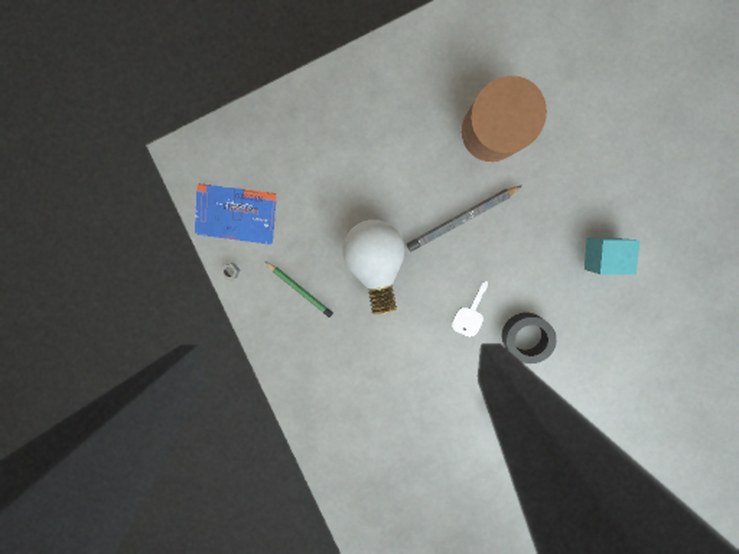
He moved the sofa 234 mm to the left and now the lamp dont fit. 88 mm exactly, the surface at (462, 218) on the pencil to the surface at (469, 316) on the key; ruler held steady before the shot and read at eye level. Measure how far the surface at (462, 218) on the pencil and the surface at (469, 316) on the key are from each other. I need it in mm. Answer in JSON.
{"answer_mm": 88}
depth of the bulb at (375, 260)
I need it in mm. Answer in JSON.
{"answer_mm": 292}
